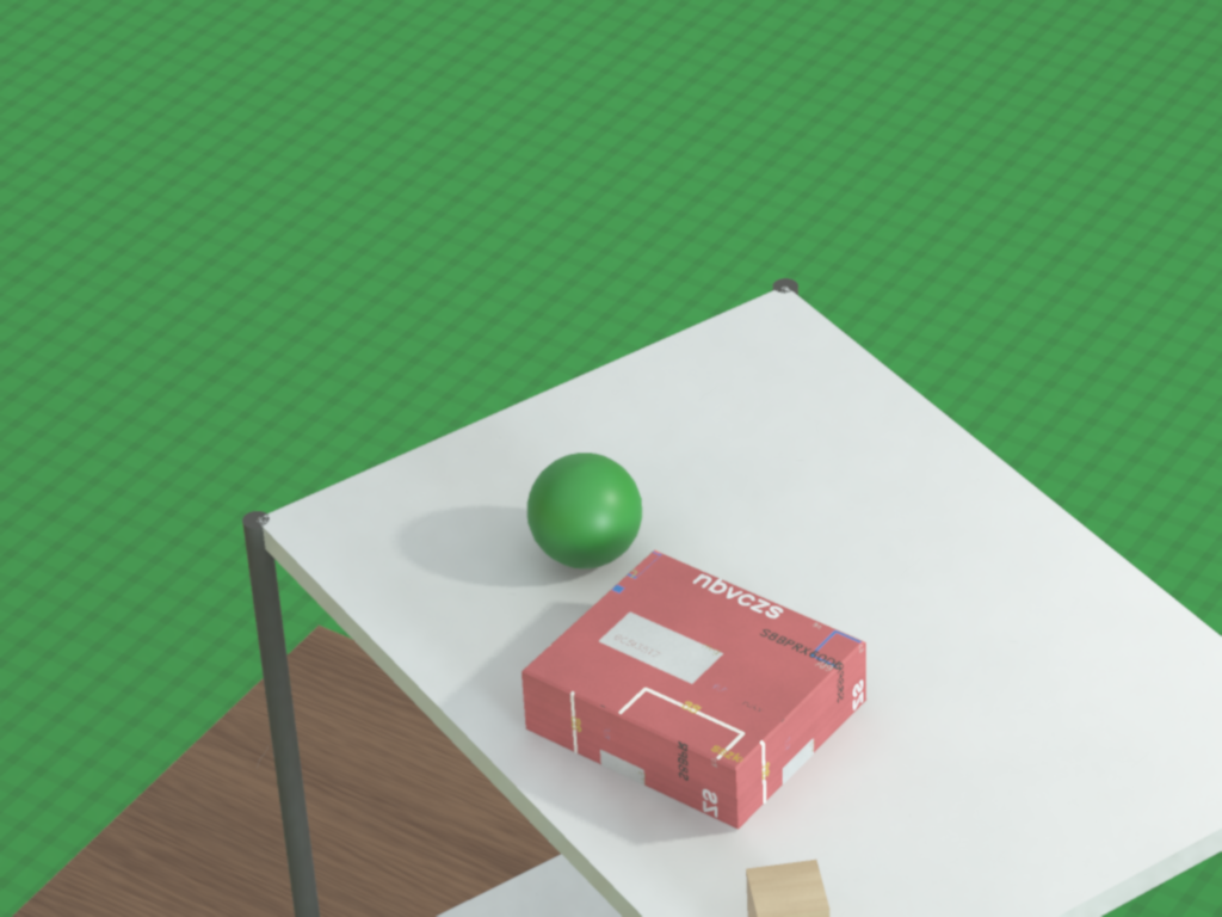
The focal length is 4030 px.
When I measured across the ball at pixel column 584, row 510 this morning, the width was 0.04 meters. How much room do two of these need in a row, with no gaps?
0.08 meters
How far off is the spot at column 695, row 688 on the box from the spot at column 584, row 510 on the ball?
0.09 meters
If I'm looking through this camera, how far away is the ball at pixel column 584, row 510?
1.38 meters
